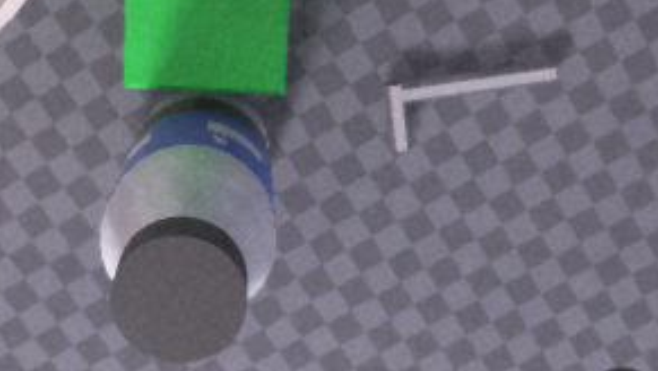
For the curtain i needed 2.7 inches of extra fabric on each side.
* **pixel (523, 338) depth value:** 14.4 inches.
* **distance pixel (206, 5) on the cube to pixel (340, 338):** 5.4 inches.
